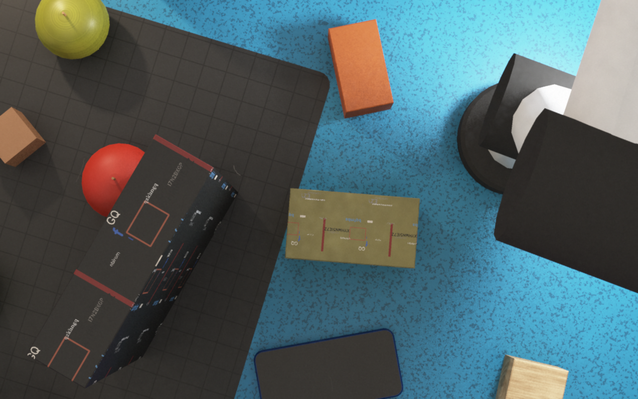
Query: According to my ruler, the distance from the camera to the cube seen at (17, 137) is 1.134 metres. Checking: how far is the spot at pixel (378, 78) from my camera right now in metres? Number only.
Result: 1.133
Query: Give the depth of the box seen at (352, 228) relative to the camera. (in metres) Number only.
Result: 1.091
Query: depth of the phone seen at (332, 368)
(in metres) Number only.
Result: 1.156
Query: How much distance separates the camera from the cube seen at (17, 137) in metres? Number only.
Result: 1.134
